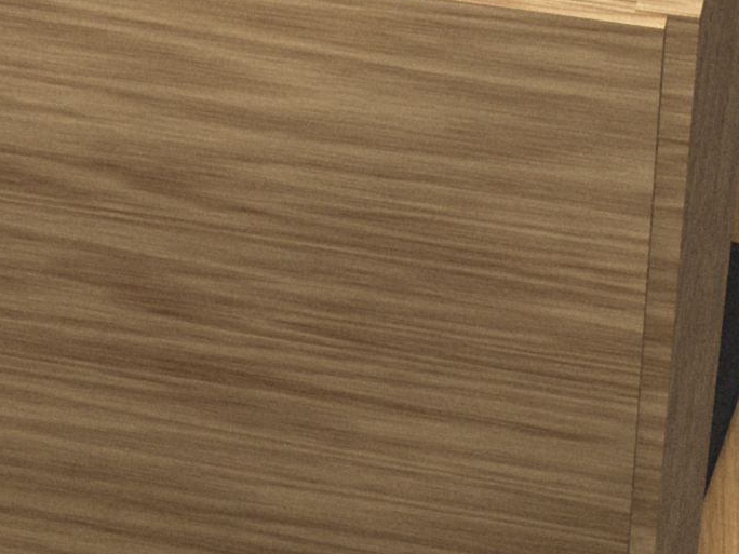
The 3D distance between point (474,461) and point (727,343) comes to 27.1 inches.
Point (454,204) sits 18.9 inches from the camera.
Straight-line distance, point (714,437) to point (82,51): 29.3 inches.
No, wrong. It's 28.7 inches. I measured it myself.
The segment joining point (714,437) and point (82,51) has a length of 28.7 inches.
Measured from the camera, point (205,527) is 22.6 inches away.
